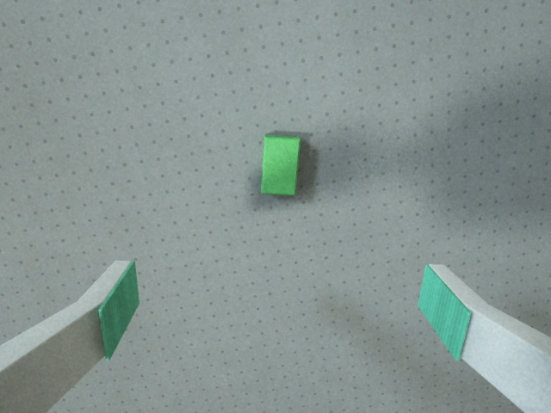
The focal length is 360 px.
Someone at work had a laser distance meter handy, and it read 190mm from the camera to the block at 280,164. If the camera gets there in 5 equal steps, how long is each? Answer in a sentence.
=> Going by the figure you gave, it's 38mm.
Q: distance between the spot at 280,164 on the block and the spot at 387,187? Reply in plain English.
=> Straight-line distance, the spot at 280,164 on the block to the spot at 387,187: 65mm.
